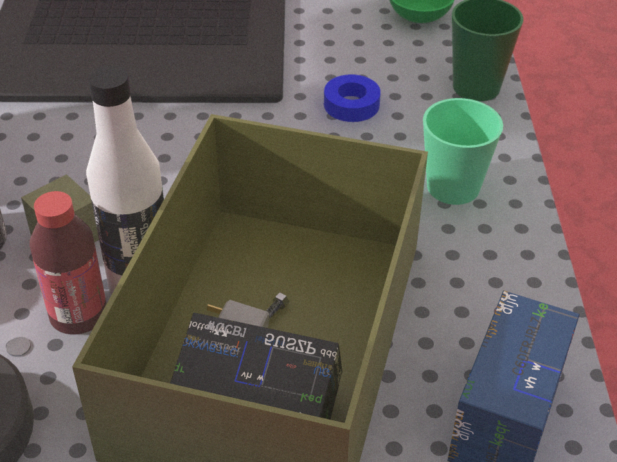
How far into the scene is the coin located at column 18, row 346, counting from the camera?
86.1 centimeters
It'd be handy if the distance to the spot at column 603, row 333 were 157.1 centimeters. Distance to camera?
166.8 centimeters
